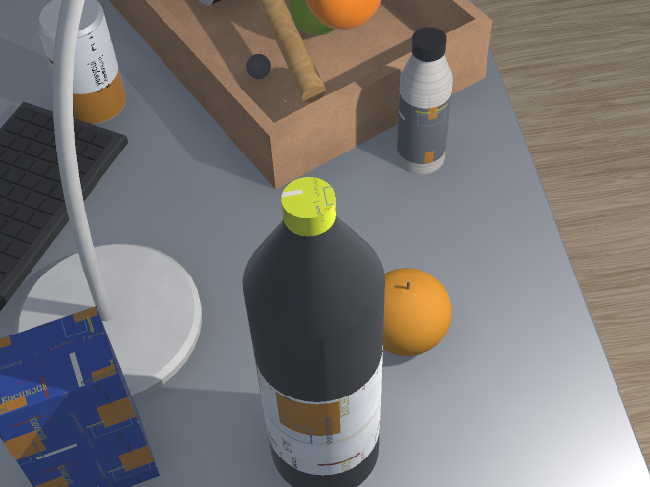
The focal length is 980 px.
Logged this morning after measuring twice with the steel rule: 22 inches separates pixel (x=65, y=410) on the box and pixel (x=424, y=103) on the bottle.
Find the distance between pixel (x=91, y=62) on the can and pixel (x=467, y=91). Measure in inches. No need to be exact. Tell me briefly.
Straight line: 20 inches.
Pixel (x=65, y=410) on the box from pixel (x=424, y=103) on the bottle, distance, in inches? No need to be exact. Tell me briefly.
From what you told me, 22 inches.
